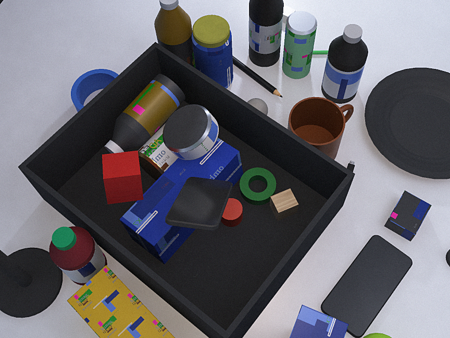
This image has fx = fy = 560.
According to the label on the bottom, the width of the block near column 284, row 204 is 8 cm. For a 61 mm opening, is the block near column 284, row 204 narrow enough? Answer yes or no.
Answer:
No.
